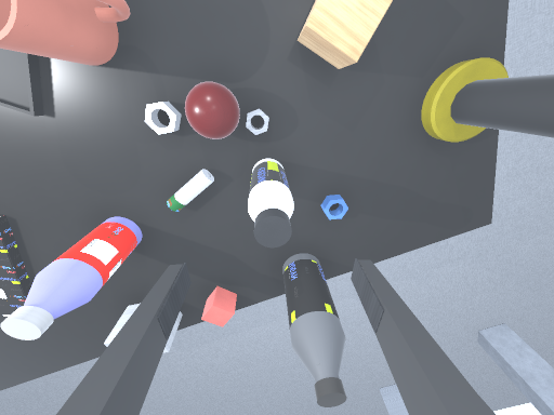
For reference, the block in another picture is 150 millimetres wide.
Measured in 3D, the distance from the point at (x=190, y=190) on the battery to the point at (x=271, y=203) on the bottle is 146 millimetres.
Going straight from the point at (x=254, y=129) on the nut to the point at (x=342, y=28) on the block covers 125 millimetres.
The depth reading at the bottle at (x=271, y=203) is 181 millimetres.
